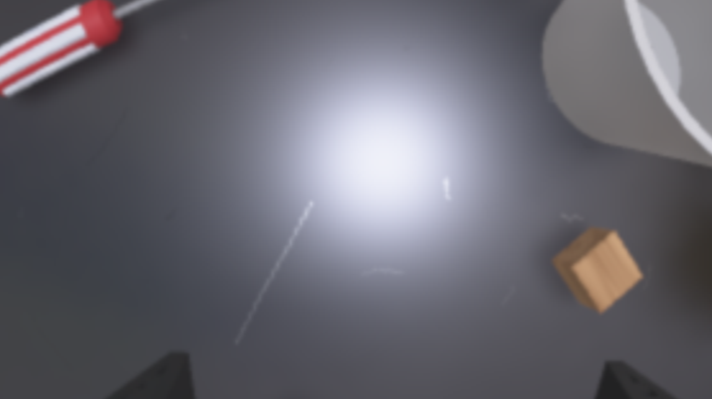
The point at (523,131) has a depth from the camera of 199 millimeters.
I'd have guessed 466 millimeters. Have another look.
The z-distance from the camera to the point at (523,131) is 199 millimeters.
